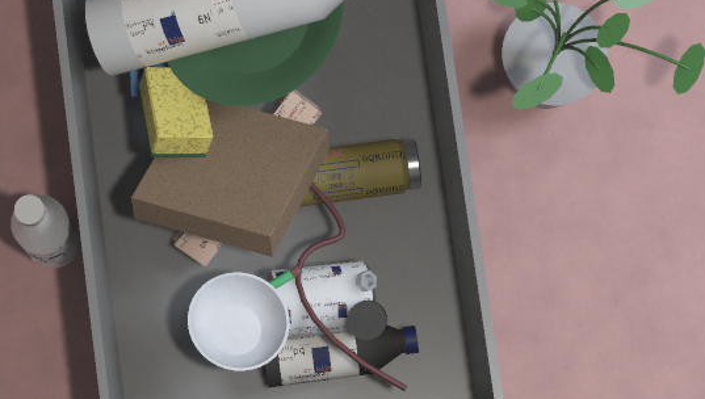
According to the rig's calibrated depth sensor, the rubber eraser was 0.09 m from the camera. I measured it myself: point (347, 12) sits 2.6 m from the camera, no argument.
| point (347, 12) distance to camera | 2.6 m. |
